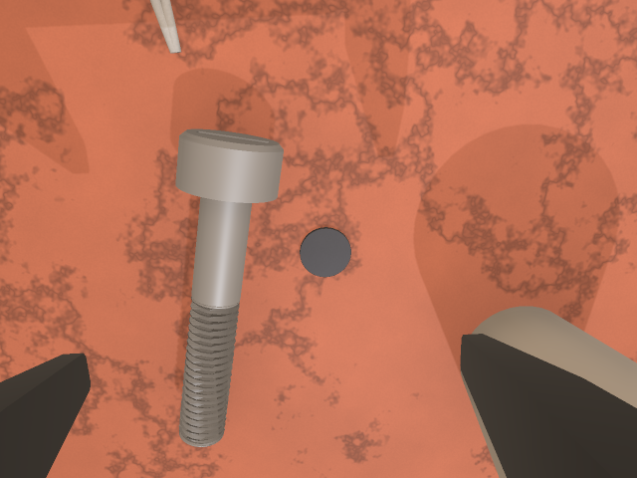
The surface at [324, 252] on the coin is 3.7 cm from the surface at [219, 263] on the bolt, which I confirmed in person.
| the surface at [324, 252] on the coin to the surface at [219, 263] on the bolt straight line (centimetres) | 3.7 |
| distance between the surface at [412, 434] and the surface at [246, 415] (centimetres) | 6.2 |
